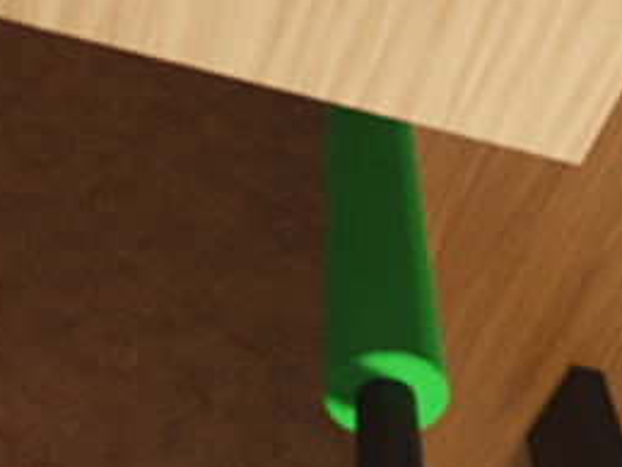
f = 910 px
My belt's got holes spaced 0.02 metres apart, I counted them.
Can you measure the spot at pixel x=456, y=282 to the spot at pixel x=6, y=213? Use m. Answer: 0.93 metres
